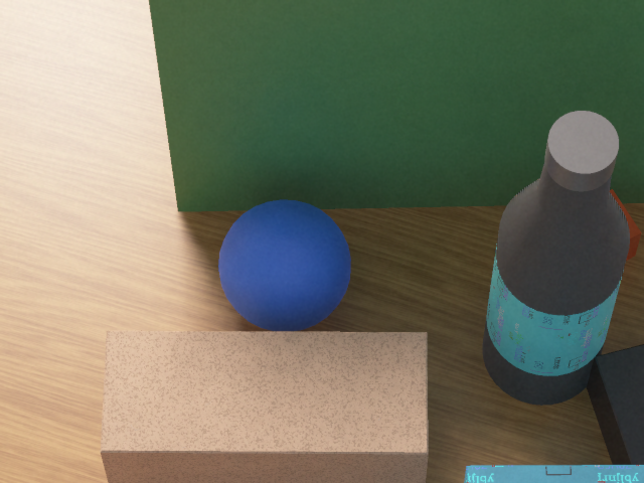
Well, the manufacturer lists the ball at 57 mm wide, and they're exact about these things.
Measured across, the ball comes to 57 mm.
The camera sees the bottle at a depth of 934 mm.
